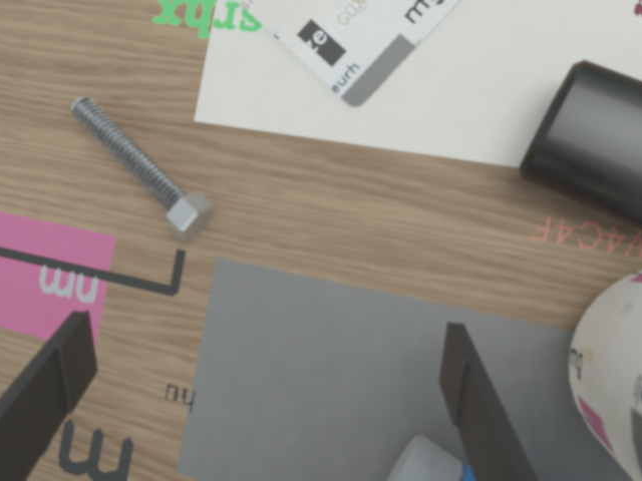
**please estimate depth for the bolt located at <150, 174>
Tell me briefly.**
163 millimetres or so.

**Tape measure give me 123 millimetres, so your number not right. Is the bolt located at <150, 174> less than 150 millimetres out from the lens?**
Yes.

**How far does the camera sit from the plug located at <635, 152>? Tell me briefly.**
93 millimetres.

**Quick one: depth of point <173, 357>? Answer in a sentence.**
It's 128 millimetres away.

